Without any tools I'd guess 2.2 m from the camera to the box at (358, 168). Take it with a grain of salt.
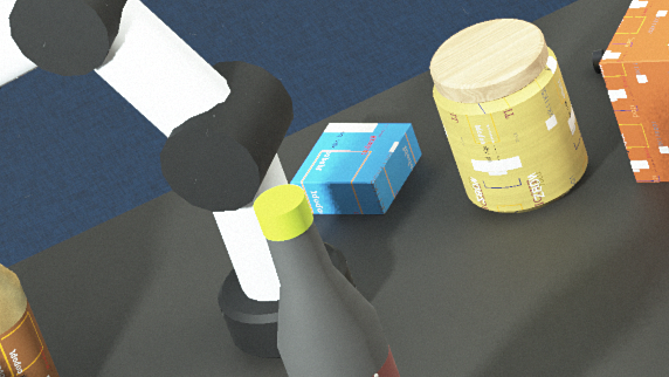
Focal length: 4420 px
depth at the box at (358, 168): 2.86 m
